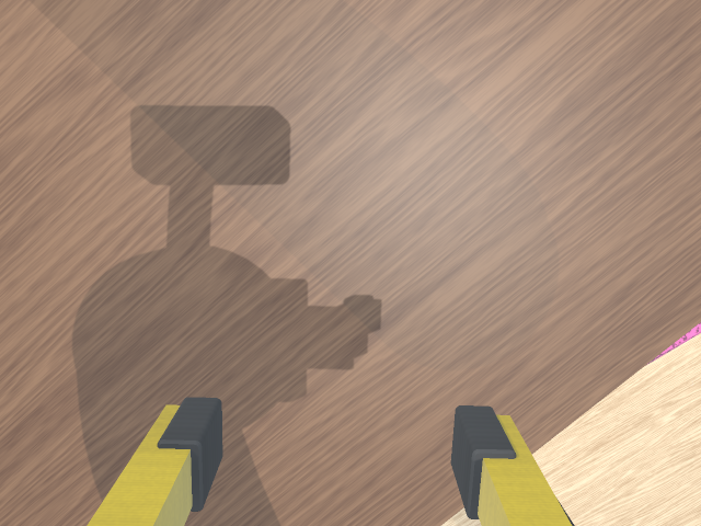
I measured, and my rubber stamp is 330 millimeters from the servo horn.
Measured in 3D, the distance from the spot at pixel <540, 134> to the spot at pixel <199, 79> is 129 millimeters.
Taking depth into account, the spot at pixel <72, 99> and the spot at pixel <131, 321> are 86 millimeters apart.
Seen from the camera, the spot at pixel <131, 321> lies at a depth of 229 millimeters.
